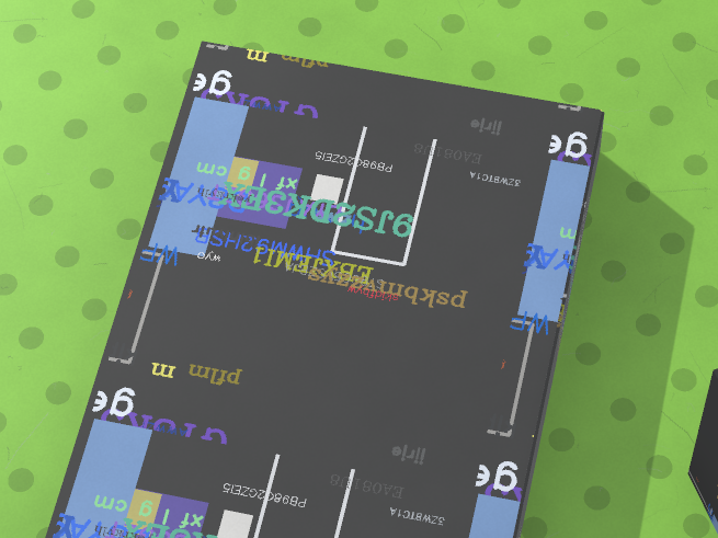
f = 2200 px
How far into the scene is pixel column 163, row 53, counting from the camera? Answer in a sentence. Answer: The camera sees pixel column 163, row 53 at a depth of 75.2 cm.
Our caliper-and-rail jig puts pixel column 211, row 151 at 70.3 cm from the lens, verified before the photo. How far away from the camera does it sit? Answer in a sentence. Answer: Along the camera's viewing axis, pixel column 211, row 151 is 70.3 cm out.
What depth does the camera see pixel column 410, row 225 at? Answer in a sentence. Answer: Seen from the camera, pixel column 410, row 225 lies at a depth of 68.8 cm.
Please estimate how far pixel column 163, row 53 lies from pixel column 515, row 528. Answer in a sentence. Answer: The Euclidean distance from pixel column 163, row 53 to pixel column 515, row 528 measures 21.8 cm.
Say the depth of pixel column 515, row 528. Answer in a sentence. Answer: In camera coordinates, pixel column 515, row 528 has a depth of 63.9 cm.
